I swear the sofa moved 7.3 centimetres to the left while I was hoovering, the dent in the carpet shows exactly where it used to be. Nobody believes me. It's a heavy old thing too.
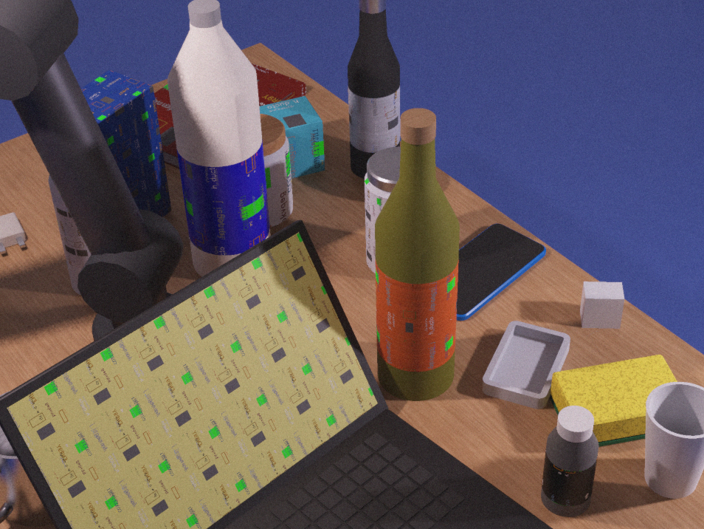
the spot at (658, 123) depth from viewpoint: 317.7 centimetres
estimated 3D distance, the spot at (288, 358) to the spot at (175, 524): 17.8 centimetres
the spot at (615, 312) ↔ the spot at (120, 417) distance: 52 centimetres
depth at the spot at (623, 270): 274 centimetres
